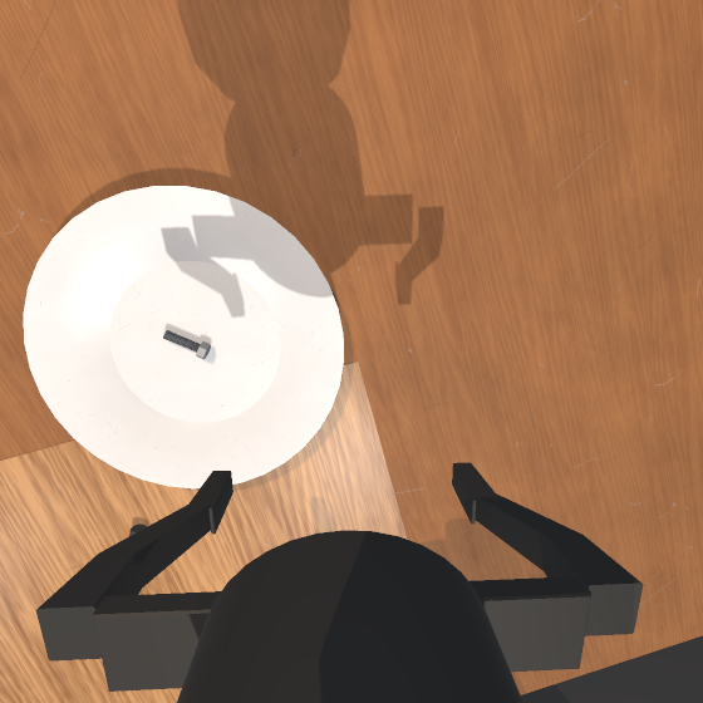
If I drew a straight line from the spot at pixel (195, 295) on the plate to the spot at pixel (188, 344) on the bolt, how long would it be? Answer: 3 cm.
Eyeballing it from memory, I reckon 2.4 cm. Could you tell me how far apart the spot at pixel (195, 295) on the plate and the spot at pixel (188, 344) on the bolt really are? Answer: 3 cm.
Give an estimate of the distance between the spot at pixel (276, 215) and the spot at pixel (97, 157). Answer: 10.2 cm.
